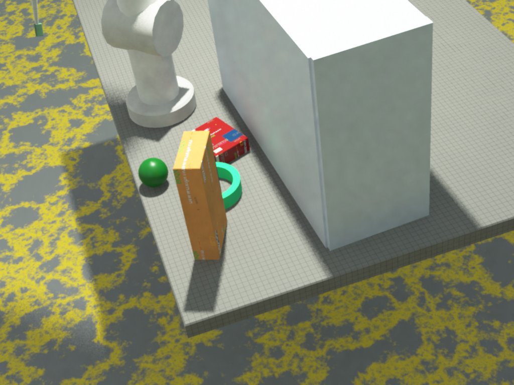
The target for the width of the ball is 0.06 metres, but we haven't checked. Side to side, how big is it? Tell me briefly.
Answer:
Around 0.05 metres, I'd say.
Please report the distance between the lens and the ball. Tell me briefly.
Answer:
Roughly 1.39 metres.
